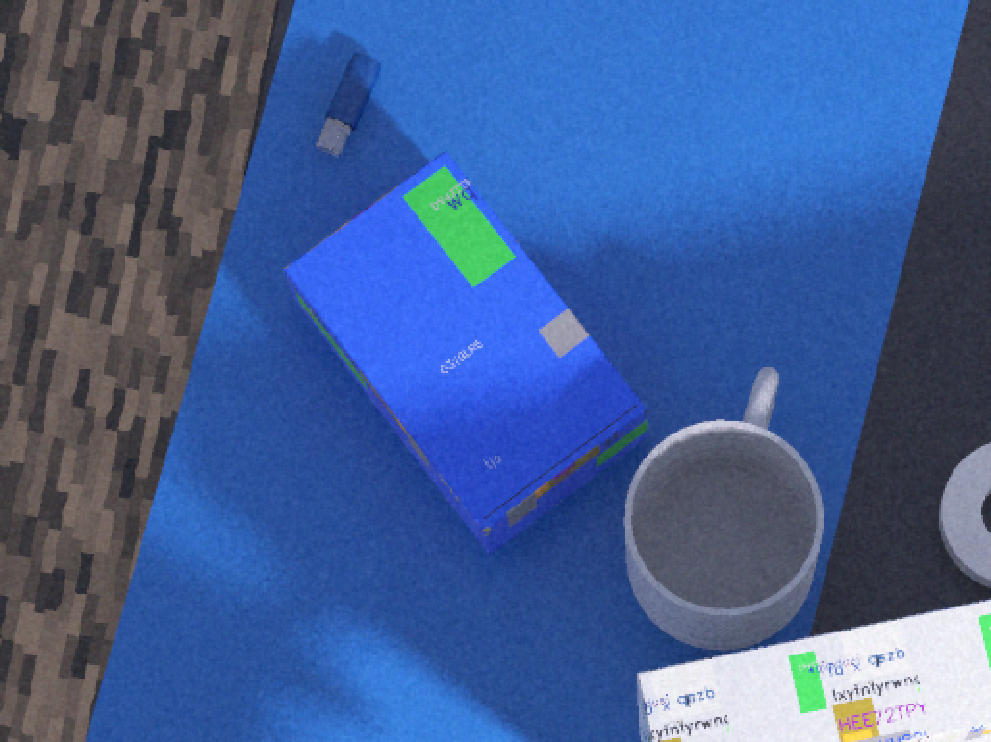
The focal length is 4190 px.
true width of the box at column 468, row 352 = 10 centimetres.
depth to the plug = 200 centimetres.
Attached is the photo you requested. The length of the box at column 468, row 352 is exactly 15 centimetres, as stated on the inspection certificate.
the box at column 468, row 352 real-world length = 15 centimetres.
